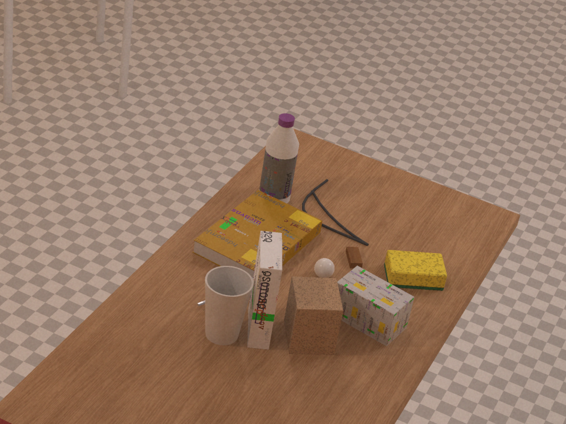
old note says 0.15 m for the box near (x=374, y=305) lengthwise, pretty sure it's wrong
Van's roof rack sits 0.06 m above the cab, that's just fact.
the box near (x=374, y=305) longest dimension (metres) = 0.13
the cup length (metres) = 0.13
